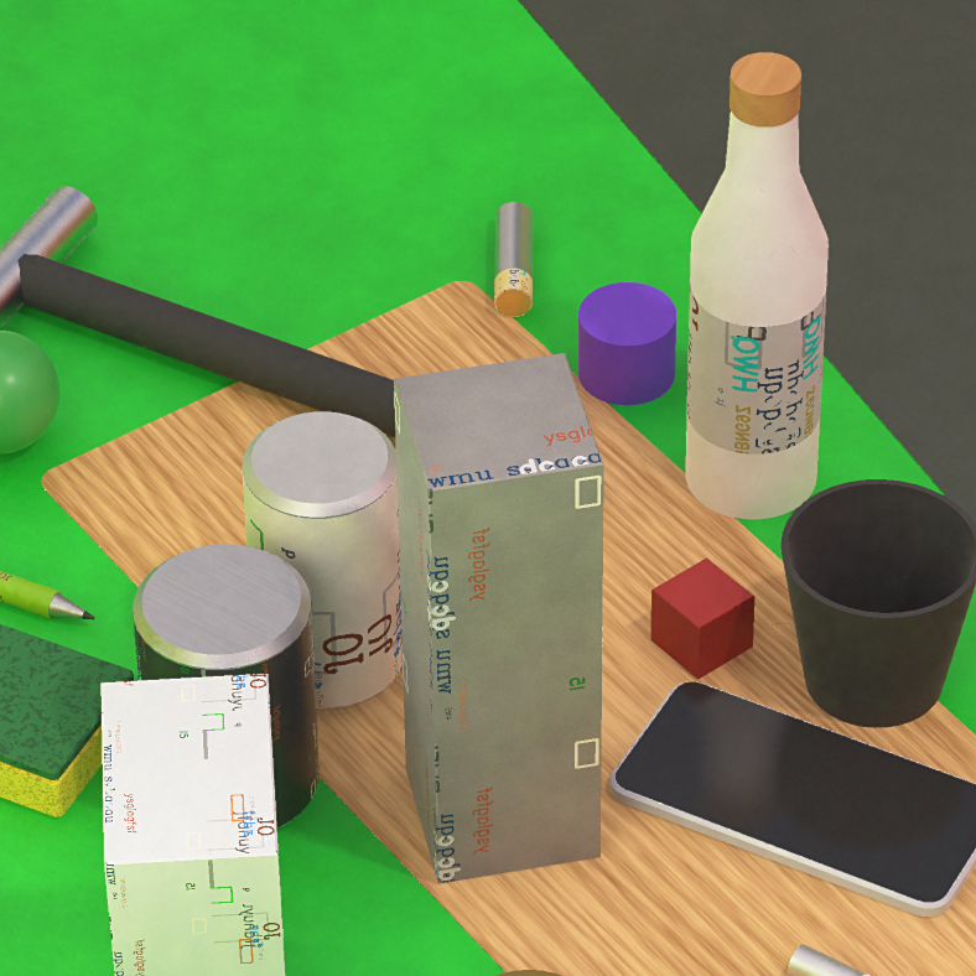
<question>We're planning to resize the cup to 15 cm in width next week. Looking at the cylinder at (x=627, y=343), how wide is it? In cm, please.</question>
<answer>roughly 4 cm</answer>
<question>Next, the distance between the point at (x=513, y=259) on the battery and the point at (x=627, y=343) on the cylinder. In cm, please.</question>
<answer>roughly 10 cm</answer>
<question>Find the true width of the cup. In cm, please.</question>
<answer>roughly 8 cm</answer>
